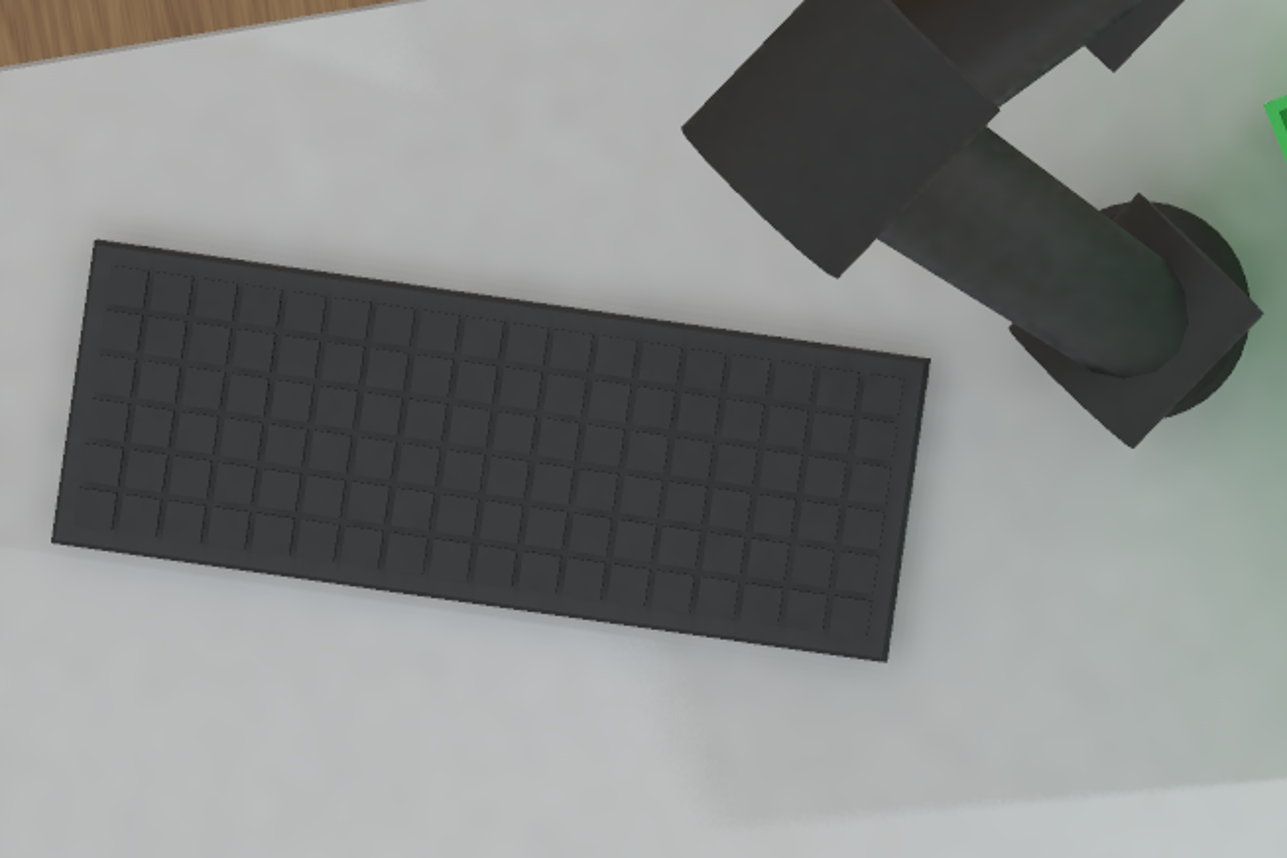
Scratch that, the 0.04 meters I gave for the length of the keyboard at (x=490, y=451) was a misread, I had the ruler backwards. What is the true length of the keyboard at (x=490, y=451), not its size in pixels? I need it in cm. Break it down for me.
Depth ≈ 249.1 cm
Edges: (74, 391), (908, 510)
Apparent size = √((908 − 74)² + (510 − 391)²) = 842 px
Focal length ≈ 5880 px
Actual size = depth × apparent size / focal length = 249.1 × 842 / 5880 = 35.7 cm
